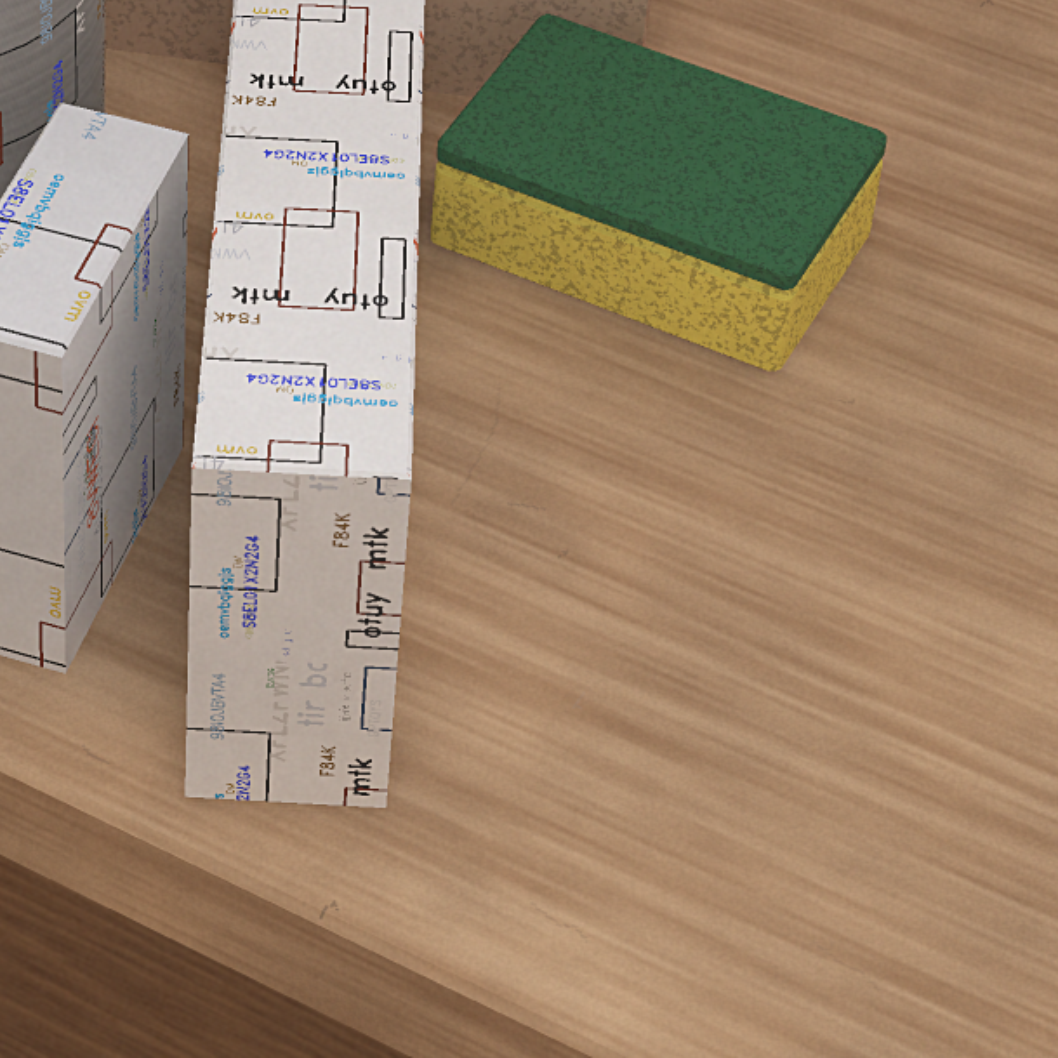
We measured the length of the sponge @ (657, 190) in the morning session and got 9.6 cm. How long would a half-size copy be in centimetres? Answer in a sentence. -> It works out to 4.8 cm.
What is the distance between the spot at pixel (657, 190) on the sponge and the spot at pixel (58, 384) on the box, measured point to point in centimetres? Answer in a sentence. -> It comes to 18.6 cm.
